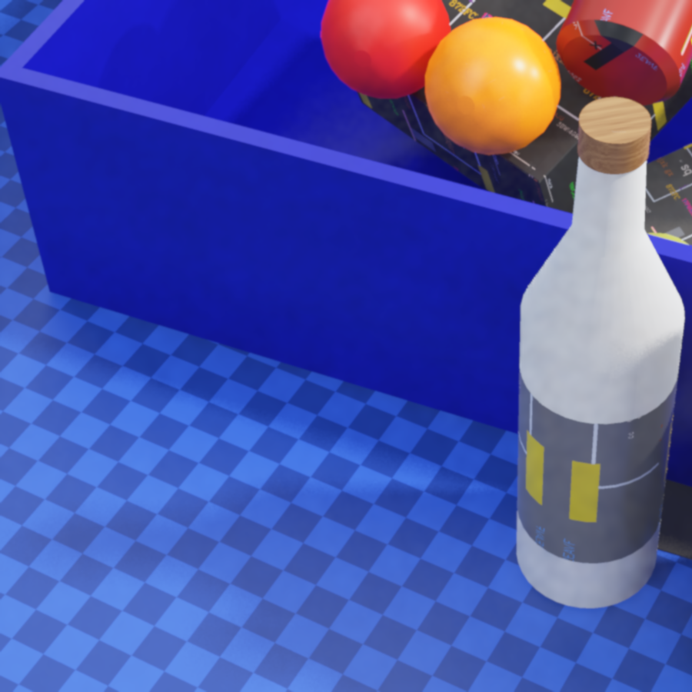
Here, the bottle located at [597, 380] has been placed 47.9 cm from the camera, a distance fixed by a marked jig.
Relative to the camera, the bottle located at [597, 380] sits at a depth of 47.9 cm.
